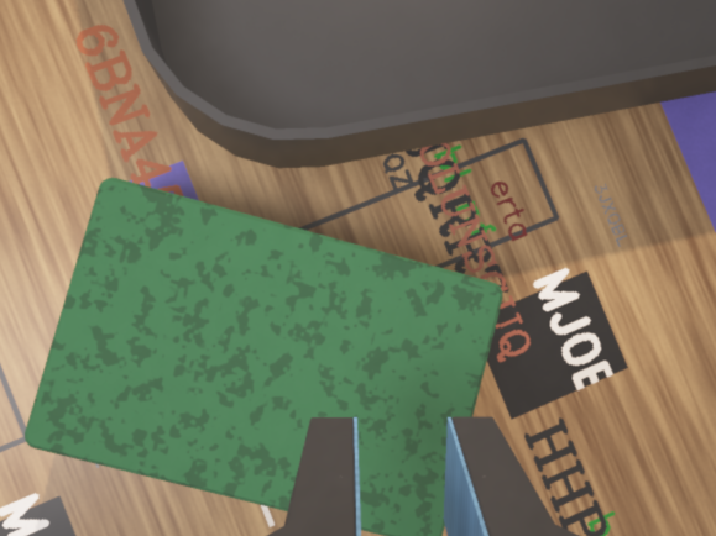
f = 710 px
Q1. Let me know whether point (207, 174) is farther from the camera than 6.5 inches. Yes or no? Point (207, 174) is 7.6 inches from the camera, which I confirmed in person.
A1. Yes

